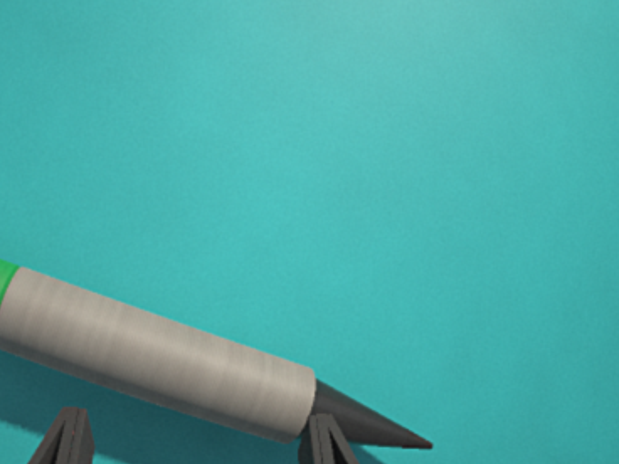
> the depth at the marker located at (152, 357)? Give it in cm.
10.3 centimeters
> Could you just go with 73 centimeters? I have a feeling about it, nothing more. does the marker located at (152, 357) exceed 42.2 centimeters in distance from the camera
No
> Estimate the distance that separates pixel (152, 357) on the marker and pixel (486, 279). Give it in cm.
9.3 centimeters
